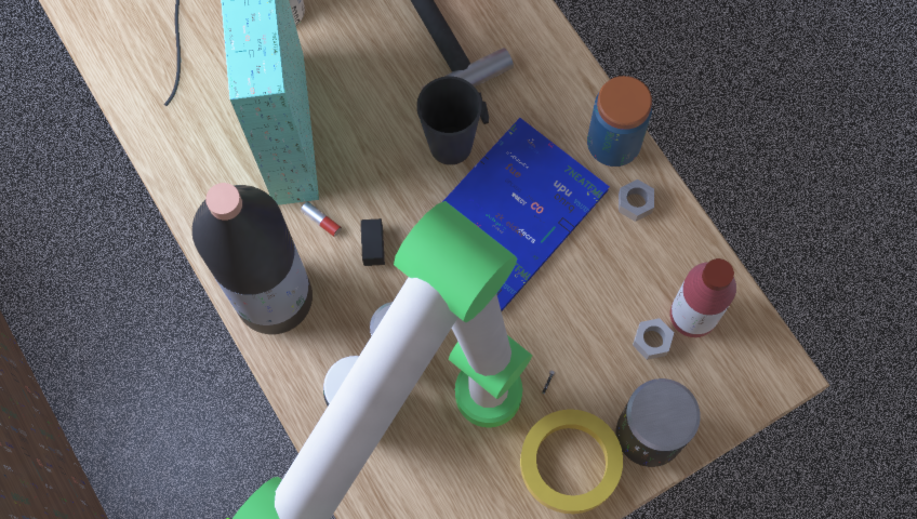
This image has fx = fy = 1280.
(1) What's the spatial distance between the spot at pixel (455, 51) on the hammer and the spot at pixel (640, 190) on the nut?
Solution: Around 0.27 meters, point to point.
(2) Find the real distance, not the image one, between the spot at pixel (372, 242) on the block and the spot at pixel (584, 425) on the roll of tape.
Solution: Approximately 0.31 meters.
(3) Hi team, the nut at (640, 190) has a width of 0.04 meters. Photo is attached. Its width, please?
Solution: Based on your figure, 0.04 meters.
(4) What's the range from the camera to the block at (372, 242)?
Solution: 1.46 meters.
